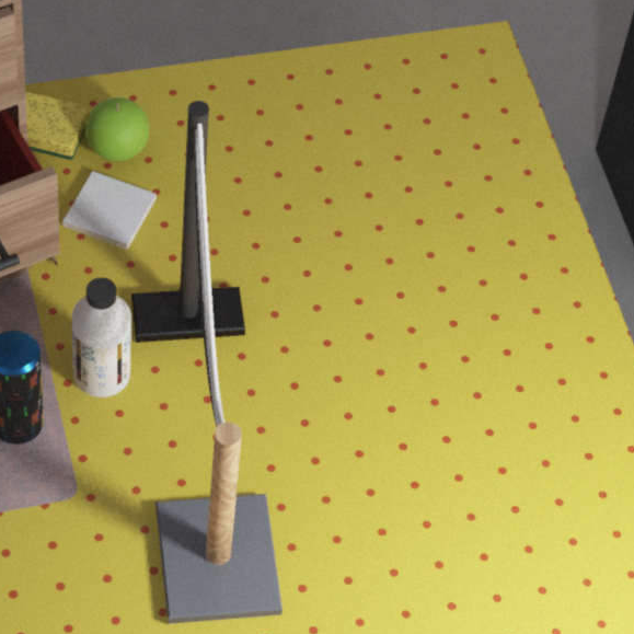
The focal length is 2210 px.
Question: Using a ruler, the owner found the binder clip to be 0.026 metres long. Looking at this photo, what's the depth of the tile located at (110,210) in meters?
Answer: Approximately 2.4 m

